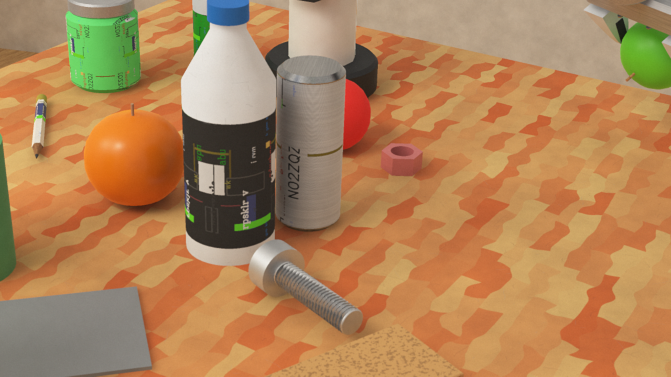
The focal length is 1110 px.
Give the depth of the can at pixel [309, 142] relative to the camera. ~854 millimeters.
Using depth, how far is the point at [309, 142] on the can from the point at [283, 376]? ~223 millimeters.
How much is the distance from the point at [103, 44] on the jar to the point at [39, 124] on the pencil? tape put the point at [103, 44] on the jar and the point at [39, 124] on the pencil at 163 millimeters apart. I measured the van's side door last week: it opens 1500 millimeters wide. 163 millimeters.
